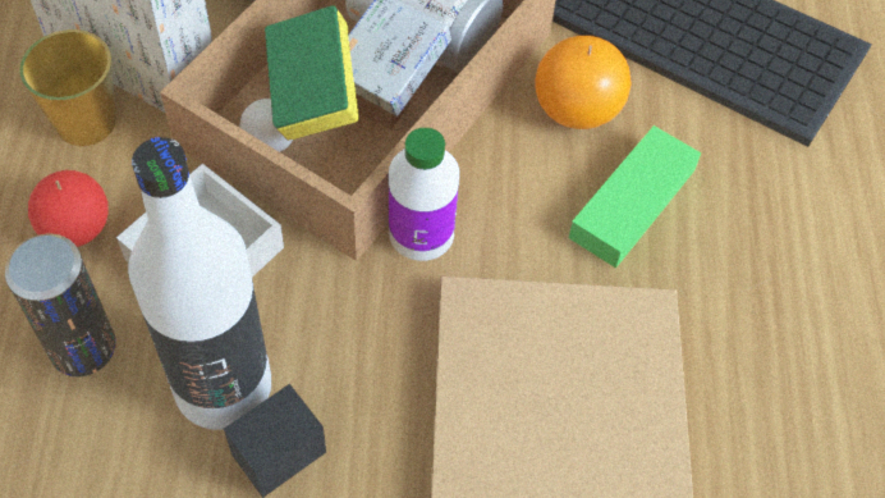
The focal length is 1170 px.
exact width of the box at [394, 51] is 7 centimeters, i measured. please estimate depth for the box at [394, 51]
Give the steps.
Real size ≈ 7.0 cm (from the question)
Opposite edges: (355, 27), (425, 76)
Size in the image = √((425 − 355)² + (76 − 27)²) = 85 px
Depth = focal length × real size / size in the image = 1170 × 7.0 / 85 = 96.4 cm
